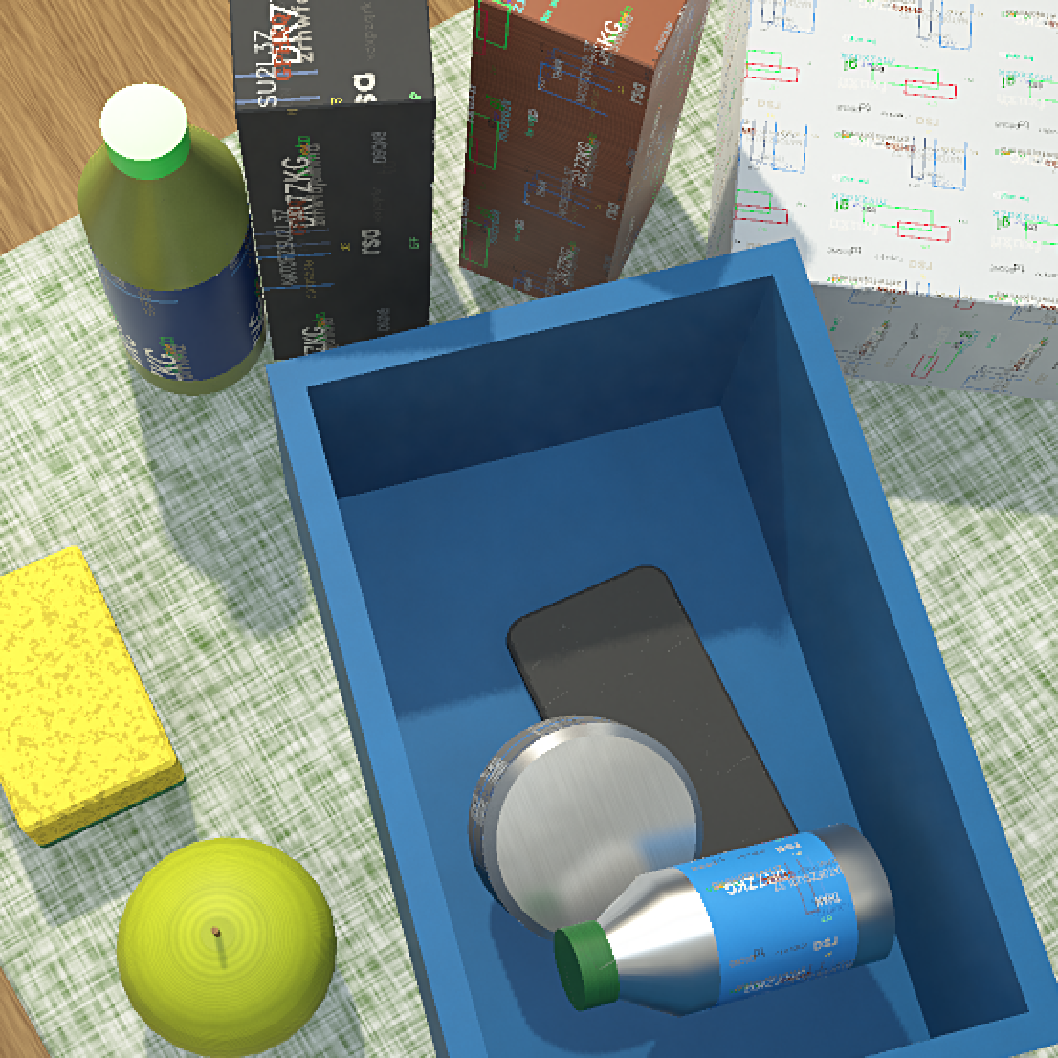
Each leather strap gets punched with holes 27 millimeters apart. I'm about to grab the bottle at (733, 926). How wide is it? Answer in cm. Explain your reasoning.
Distance ≈ 65.1 cm
Edge pixels: (704, 857), (742, 998)
Apparent size = √((742 − 704)² + (998 − 857)²) = 146 px
Focal length ≈ 1840 px
Physical size = distance × apparent size ÷ focal length = 65.1 × 146 ÷ 1840 = 5.2 cm
